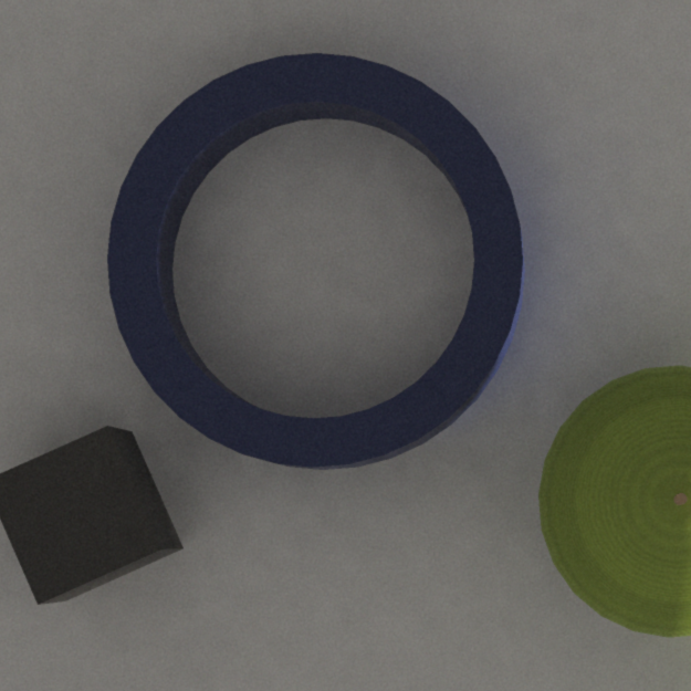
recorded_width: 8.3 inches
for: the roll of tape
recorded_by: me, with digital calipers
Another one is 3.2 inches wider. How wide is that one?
11.5 inches
